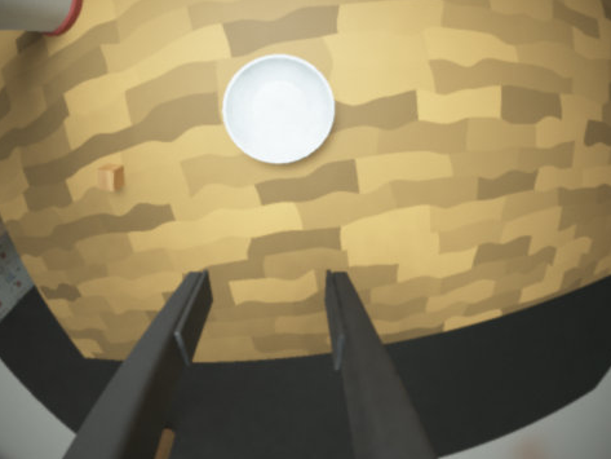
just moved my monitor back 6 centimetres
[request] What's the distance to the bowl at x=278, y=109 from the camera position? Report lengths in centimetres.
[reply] 34.2 cm
